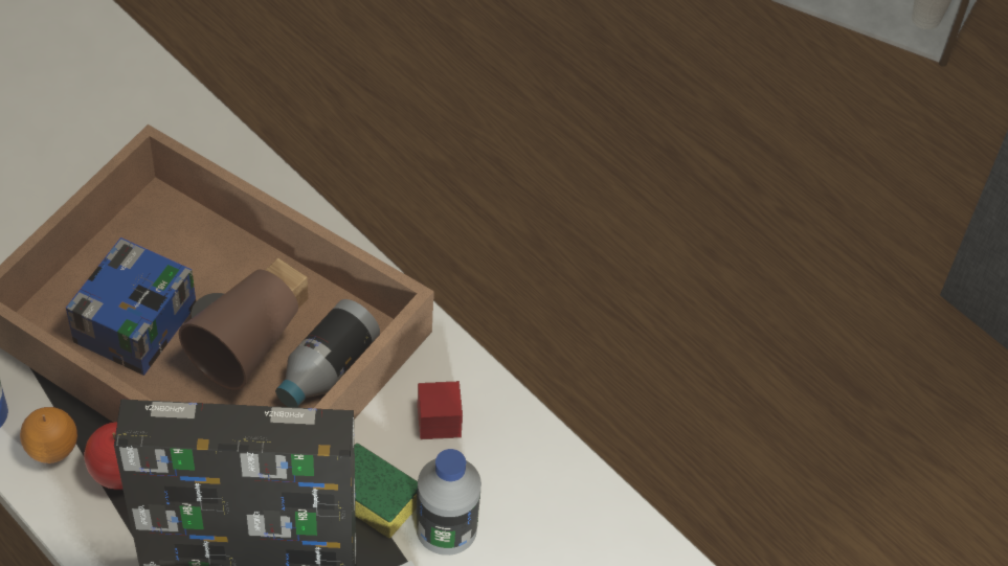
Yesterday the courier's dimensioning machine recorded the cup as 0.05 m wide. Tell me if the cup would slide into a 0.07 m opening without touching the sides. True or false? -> true
